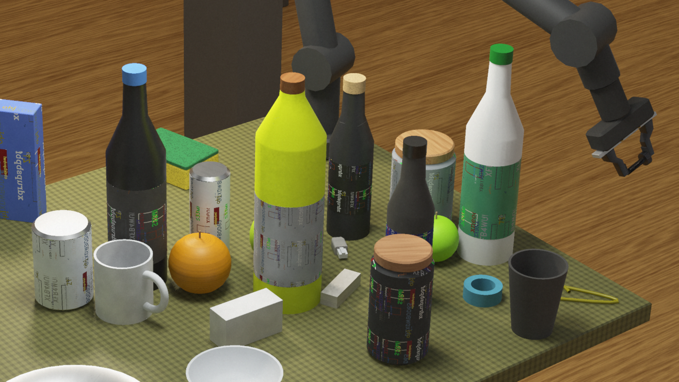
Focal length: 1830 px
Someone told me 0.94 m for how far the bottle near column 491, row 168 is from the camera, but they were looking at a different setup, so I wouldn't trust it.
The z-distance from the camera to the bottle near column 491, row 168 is 2.38 m.
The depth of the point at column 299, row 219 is 2.26 m.
